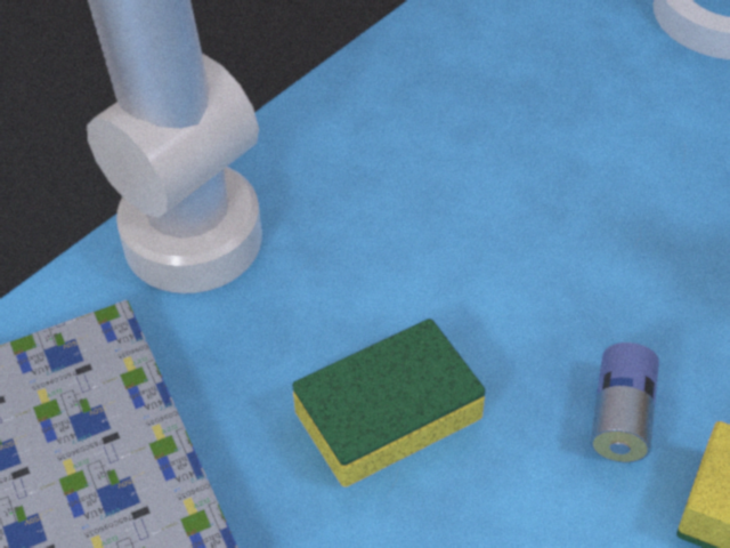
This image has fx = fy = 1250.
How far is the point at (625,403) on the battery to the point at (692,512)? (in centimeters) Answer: about 7.2 cm
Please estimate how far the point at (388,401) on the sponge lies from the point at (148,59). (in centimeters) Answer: about 22.8 cm
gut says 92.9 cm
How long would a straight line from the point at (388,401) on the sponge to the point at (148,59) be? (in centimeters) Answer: about 22.8 cm
